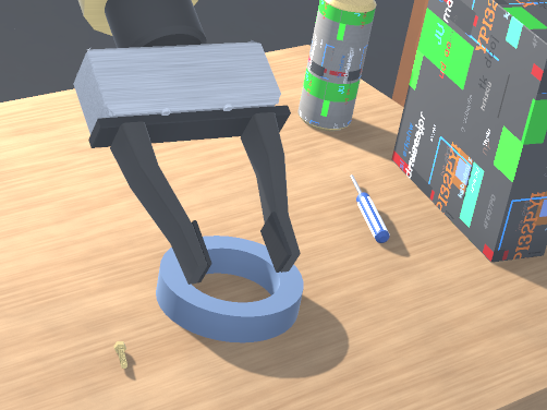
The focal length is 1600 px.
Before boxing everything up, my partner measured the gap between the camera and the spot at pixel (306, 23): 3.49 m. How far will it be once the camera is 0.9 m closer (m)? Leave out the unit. 2.59
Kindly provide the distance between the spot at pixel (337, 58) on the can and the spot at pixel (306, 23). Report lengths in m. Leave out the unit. 2.13
